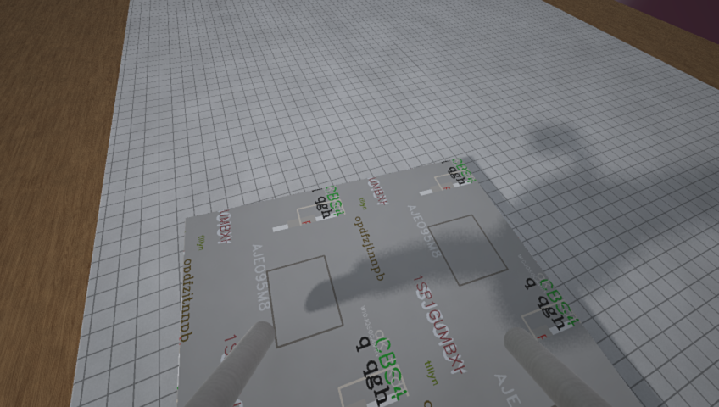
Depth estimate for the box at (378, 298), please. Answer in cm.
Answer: The box at (378, 298) sits 15.3 cm from the camera.
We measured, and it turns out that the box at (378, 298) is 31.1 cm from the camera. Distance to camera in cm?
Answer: The camera depth at the box at (378, 298) is 31.1 cm.
